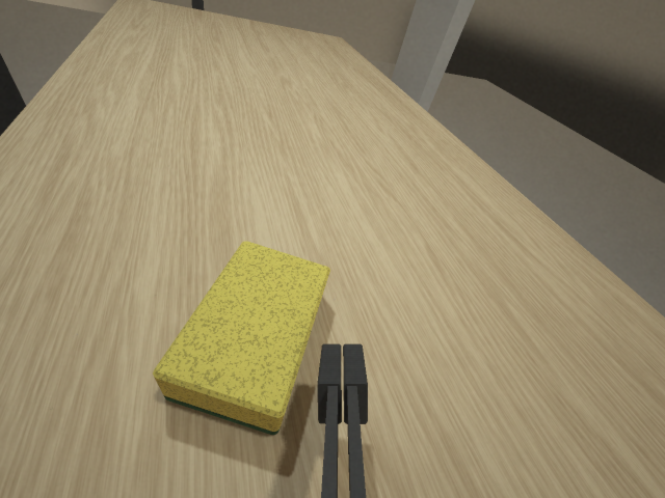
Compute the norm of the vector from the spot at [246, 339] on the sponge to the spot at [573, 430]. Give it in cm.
22 centimeters

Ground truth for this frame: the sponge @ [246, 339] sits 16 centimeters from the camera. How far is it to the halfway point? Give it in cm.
8 centimeters

